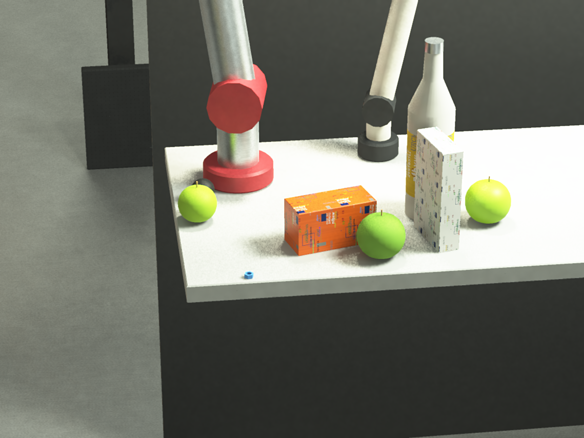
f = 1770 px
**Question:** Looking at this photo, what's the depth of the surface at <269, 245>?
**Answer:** 2.8 m.

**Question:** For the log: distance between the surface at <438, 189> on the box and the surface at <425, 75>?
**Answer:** Roughly 0.19 m.

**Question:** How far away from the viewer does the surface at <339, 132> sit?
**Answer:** Close to 3.47 m.

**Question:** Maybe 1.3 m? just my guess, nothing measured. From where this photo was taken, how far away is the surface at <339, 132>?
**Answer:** Somewhere near 3.47 m.

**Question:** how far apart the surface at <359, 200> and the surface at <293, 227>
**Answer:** Looks like 0.11 m.

